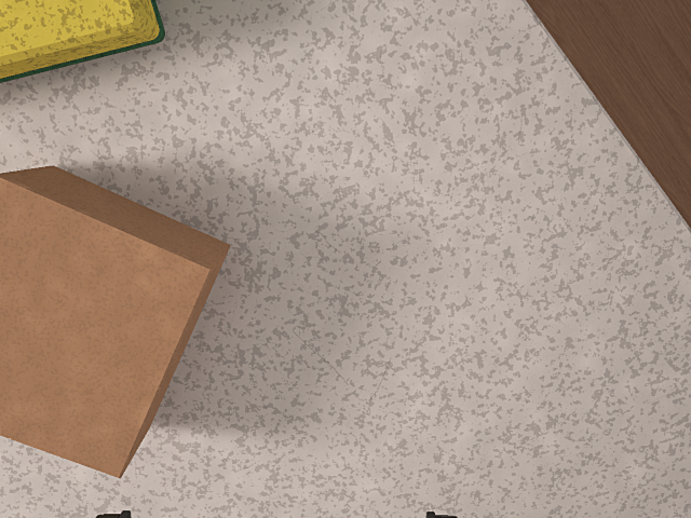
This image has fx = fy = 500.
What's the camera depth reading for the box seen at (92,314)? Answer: 17.3 cm.
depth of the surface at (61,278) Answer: 16.9 cm.
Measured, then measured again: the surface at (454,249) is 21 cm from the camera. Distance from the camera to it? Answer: 21 cm.
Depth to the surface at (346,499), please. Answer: 24 cm.
